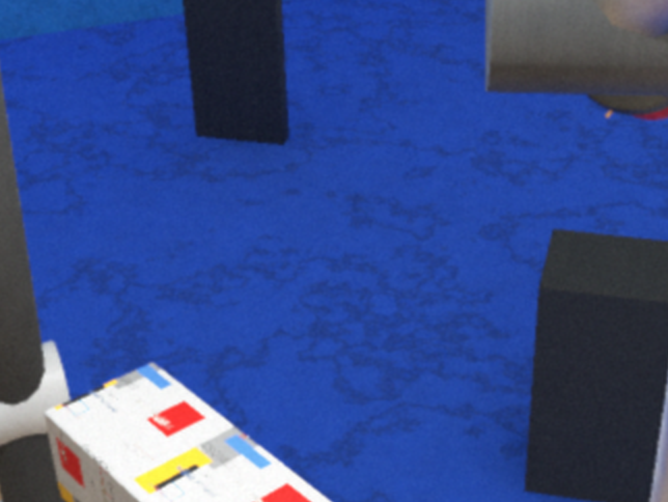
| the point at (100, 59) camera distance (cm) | 384.6 |
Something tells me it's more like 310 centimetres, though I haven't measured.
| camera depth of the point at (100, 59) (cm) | 384.6 |
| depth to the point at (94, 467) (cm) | 54.2 |
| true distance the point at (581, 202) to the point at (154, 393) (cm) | 246.2 |
